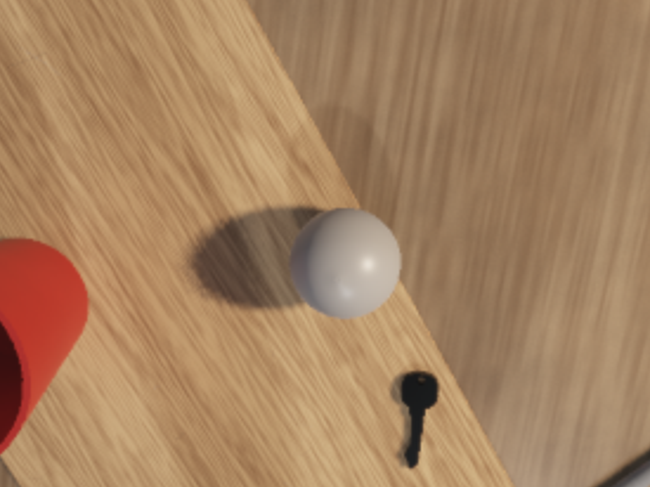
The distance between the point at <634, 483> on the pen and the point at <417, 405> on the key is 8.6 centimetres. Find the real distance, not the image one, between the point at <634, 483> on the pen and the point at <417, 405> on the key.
8.6 centimetres.

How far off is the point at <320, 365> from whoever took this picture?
32.4 centimetres.

